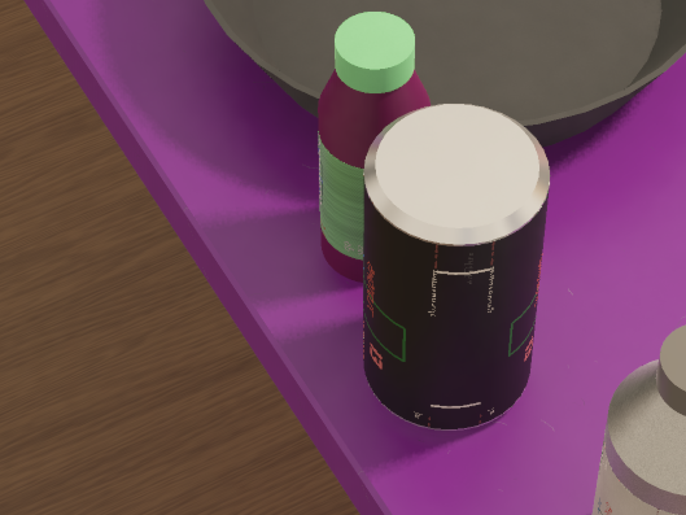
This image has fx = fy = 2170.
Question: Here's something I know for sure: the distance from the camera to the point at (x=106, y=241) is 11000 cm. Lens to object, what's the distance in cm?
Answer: 11000 cm can't be right. It looks like about 183 cm.

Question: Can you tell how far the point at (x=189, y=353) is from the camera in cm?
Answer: 175.7 cm

